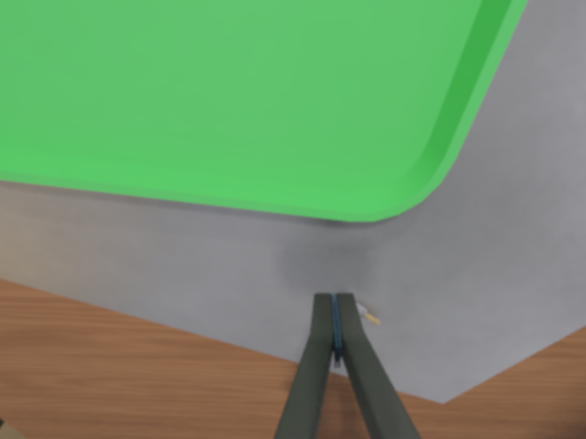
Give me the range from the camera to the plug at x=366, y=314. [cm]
20.8 cm
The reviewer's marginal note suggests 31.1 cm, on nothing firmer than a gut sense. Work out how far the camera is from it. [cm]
20.8 cm
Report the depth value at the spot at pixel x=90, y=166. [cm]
15.2 cm
